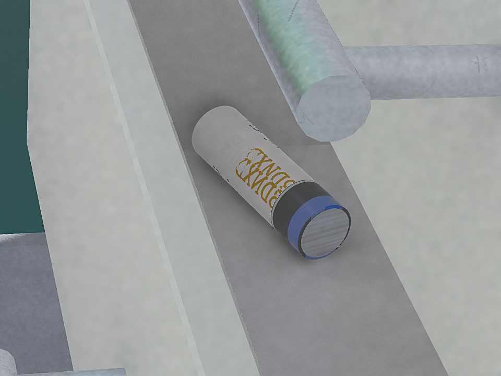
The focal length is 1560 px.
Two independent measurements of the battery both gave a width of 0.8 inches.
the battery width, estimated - 0.8 inches
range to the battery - 20.3 inches
